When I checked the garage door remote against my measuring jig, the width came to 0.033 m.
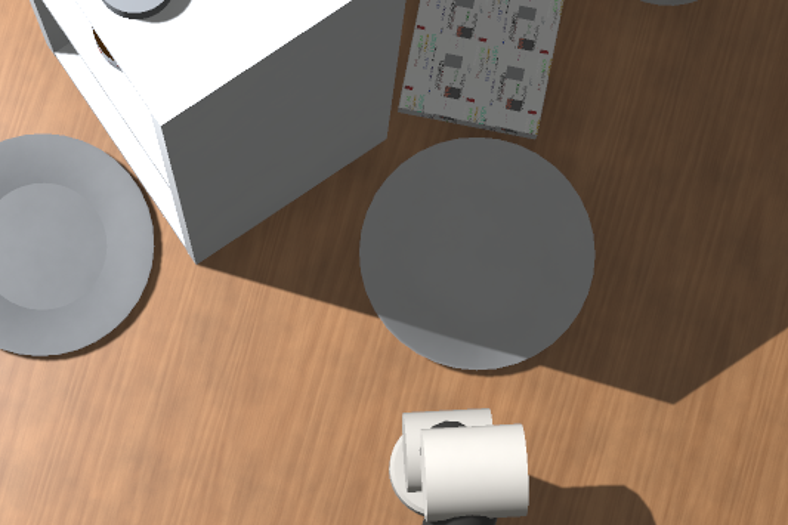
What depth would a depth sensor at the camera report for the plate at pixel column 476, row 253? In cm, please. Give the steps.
Physical size ≈ 23.1 cm
Edges: (395, 172), (559, 336)
Apparent size = √((559 − 395)² + (336 − 172)²) = 232 px
Focal length ≈ 2550 px
Depth = focal length × physical size / apparent size = 2550 × 23.1 / 232 = 253.9 cm
